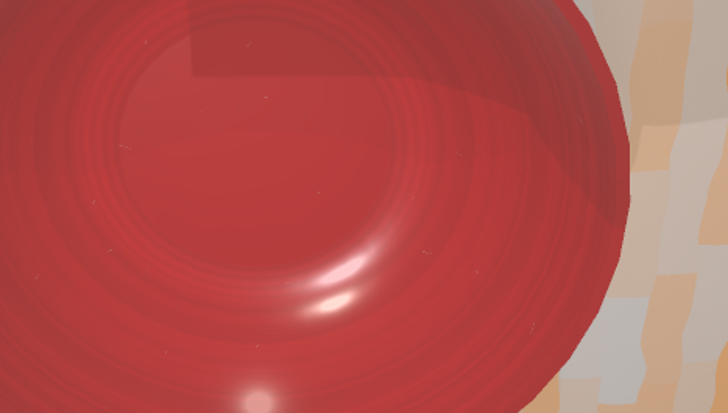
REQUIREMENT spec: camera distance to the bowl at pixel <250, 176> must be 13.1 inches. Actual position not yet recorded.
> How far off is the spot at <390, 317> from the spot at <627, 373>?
3.3 inches.
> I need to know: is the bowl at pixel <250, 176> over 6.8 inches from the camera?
Yes.
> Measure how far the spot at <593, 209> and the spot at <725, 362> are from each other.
4.3 inches.
